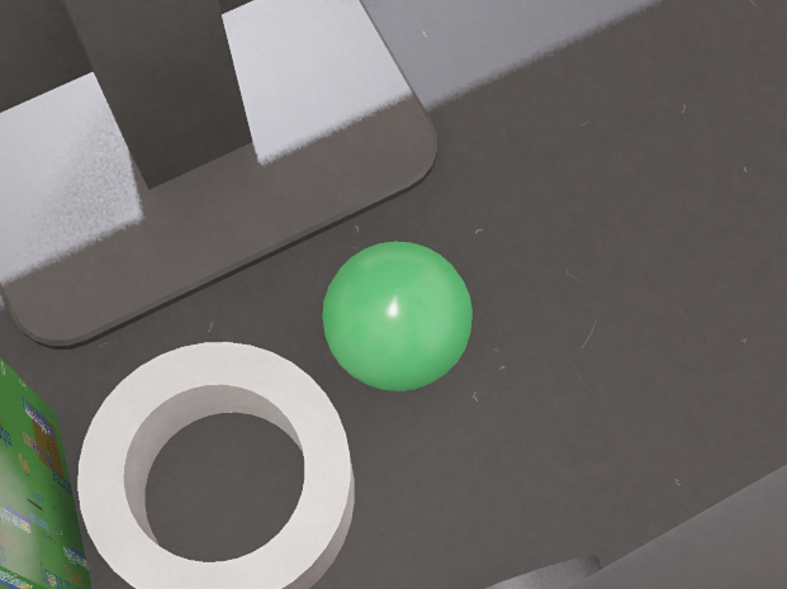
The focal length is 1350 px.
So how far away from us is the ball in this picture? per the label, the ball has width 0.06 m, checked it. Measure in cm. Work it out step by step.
True size = 6.0 cm, as given
Endpoints: (345, 264), (449, 367)
Size in the image = √((449 − 345)² + (367 − 264)²) = 146 px
Depth = focal length × true size / size in the image = 1350 × 6.0 / 146 = 55.5 cm
